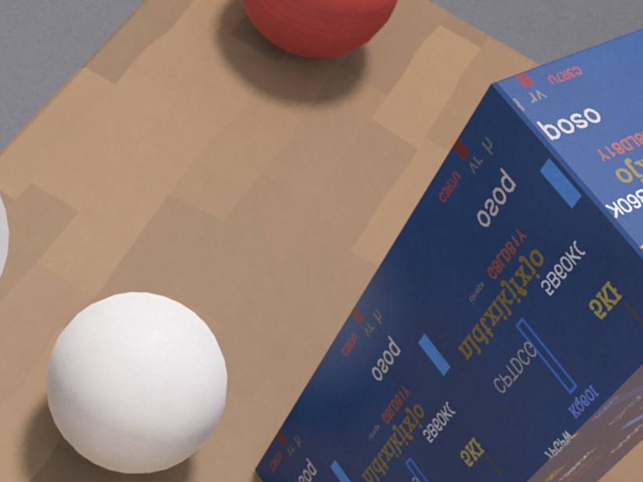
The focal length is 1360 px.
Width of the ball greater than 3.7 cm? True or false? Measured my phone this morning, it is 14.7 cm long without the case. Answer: True
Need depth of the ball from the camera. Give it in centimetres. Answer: 40
